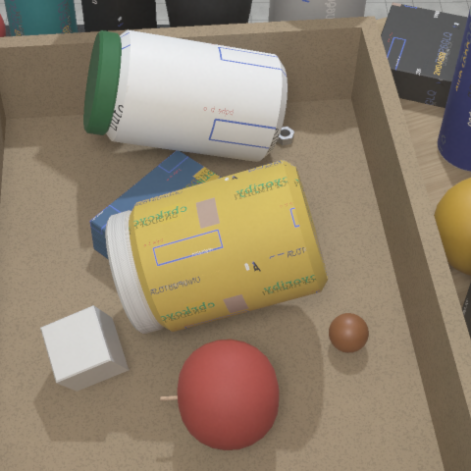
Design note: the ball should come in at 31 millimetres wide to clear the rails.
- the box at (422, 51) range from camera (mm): 796
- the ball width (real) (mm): 25
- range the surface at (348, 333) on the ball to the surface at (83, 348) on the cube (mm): 167
